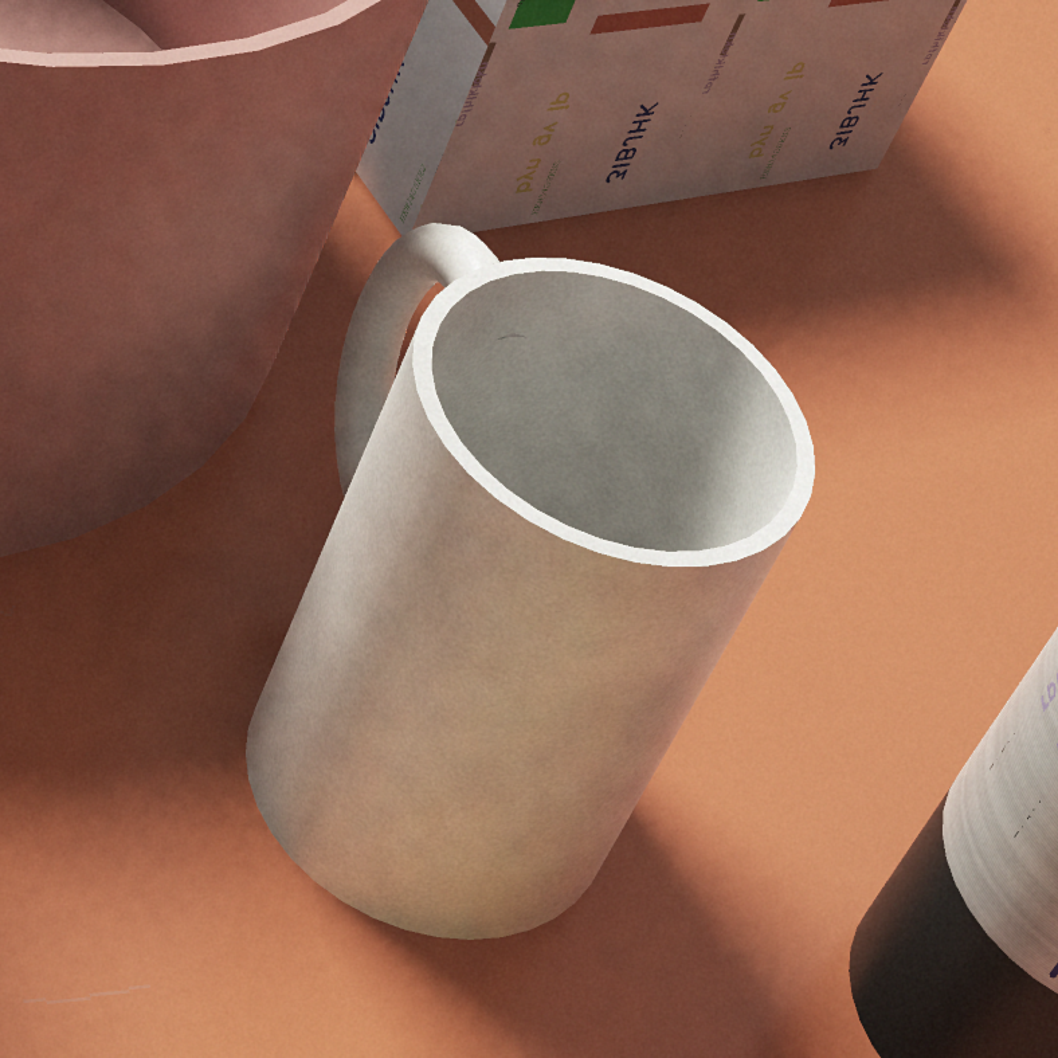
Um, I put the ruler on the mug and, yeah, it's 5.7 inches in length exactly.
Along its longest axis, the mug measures 5.7 inches.
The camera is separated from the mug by 23.6 inches.
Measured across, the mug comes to 3.3 inches.
